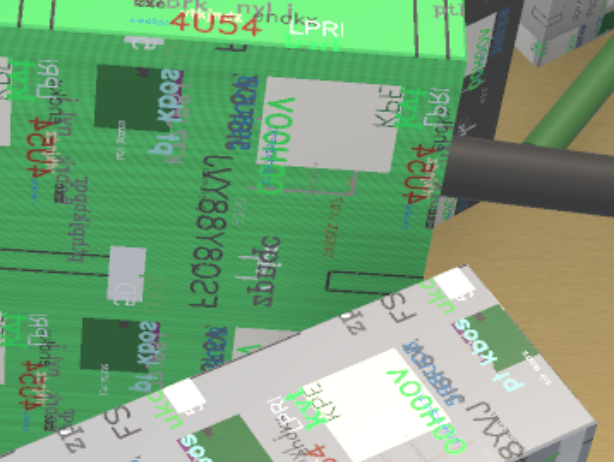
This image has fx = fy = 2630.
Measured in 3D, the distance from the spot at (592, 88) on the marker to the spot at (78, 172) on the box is 0.405 m.
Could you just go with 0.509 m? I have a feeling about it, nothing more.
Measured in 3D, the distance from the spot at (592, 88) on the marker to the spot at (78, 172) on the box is 0.405 m.
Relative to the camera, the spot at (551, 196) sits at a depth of 0.92 m.
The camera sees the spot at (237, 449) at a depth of 0.712 m.
